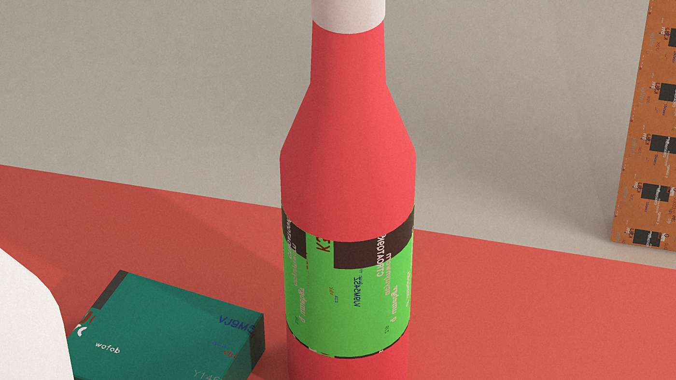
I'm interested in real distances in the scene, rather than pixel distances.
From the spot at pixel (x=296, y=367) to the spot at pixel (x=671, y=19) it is 121.8 centimetres.
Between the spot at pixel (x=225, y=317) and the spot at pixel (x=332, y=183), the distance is 13.4 centimetres.
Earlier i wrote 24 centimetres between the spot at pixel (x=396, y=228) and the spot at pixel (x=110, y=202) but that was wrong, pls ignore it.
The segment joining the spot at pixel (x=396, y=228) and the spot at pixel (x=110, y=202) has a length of 24.3 centimetres.
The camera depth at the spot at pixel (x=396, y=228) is 62.7 centimetres.
